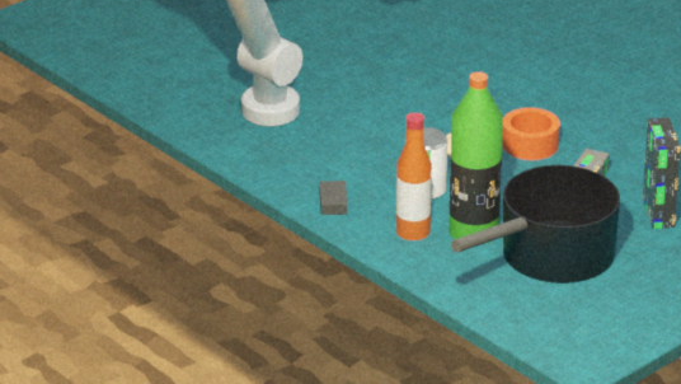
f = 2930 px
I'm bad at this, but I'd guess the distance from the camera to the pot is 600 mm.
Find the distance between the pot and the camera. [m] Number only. 5.13
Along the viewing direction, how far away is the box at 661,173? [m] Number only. 5.07
